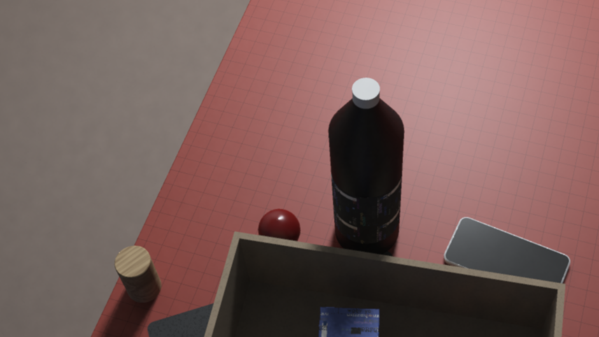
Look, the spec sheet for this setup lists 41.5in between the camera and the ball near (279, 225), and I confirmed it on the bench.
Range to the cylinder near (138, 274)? 39.9in
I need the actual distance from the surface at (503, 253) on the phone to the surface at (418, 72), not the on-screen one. 11.2in
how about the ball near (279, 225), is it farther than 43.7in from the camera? nope
